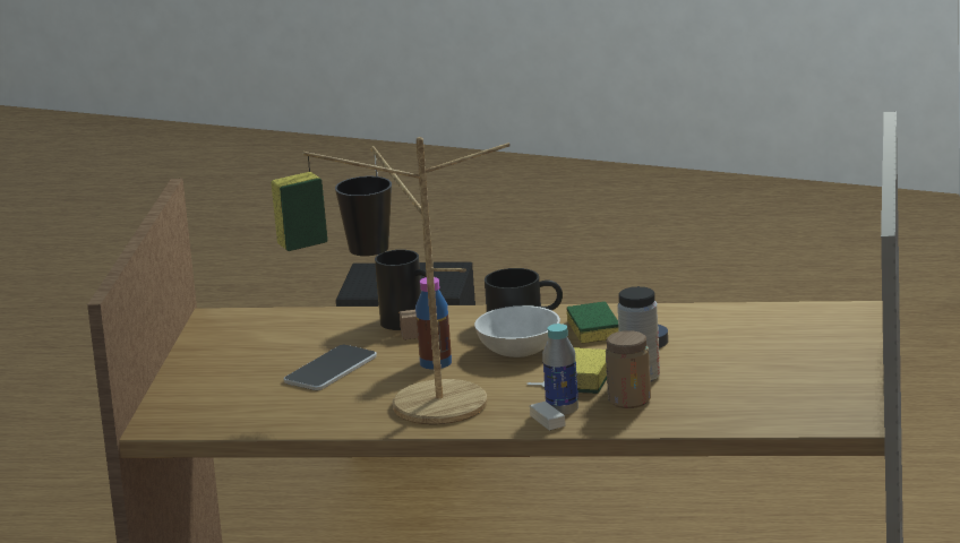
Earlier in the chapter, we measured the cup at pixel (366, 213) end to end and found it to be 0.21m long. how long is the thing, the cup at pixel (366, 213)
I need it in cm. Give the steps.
True span ≈ 21.0 cm (given)
No estimate is needed, so the answer is 21.0 cm.
